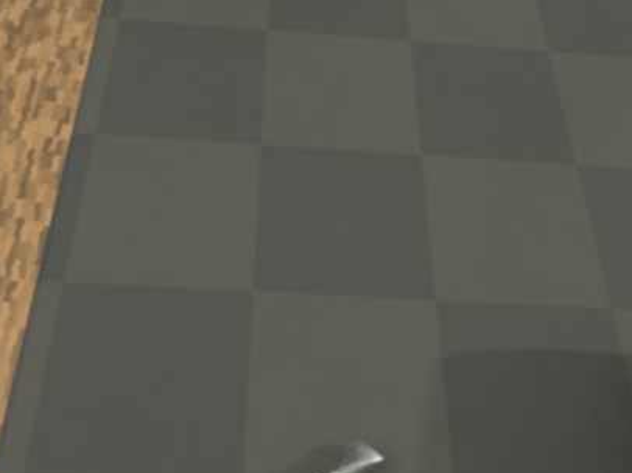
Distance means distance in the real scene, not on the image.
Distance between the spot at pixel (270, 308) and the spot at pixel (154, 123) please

approx. 60 mm

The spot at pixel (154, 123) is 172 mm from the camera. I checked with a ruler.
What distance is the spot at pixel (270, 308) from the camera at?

approx. 149 mm

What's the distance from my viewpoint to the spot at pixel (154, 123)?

172 mm

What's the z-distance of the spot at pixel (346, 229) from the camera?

approx. 162 mm

